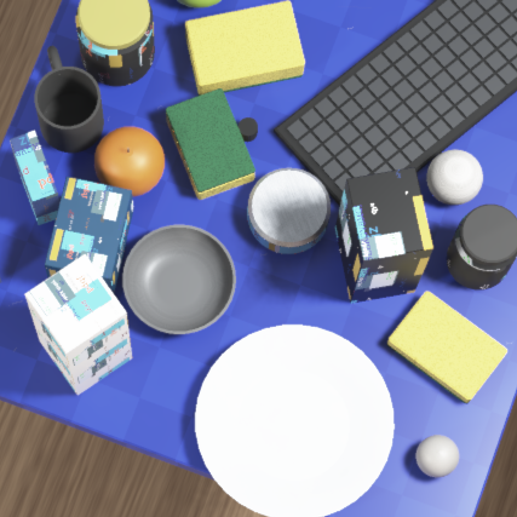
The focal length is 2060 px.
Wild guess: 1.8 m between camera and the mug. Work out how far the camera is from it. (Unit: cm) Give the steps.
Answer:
Actual size ≈ 6.7 cm
Edge pixels: (36, 102), (99, 94)
Apparent size = √((99 - 36)² + (102 - 94)²) = 64 px
Depth = focal length × actual size / apparent size = 2060 × 6.7 / 64 = 215.7 cm
